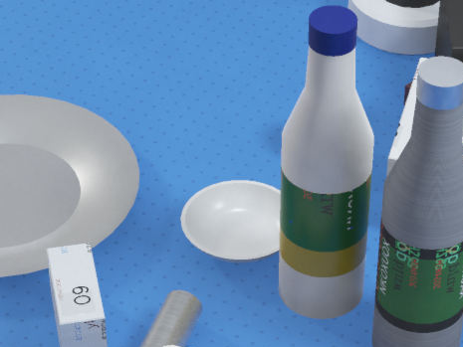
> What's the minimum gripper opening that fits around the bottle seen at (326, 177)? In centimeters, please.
5.9cm
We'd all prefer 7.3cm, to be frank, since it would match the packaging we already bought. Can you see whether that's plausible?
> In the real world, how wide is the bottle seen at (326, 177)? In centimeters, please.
5.9cm
